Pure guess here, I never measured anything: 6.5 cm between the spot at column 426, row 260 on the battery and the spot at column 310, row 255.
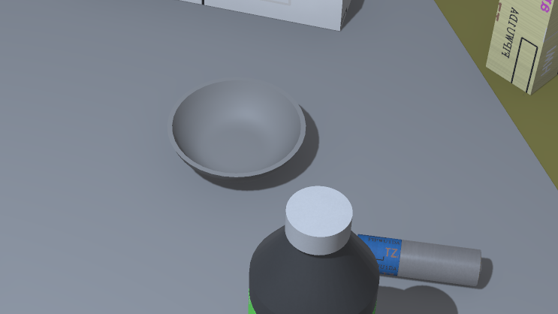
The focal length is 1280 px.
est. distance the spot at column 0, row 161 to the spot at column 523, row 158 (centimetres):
32.5
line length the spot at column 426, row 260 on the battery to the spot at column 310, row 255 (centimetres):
15.9
